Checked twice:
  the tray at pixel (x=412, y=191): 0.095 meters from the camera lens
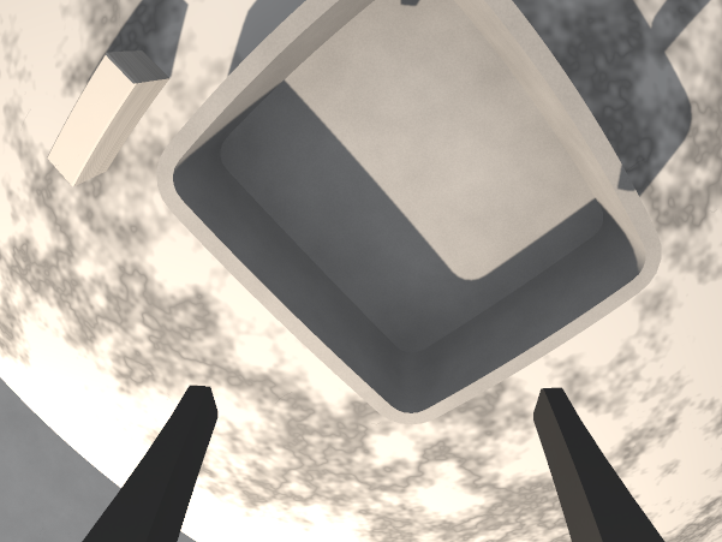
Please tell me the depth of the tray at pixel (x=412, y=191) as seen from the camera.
0.095 meters.
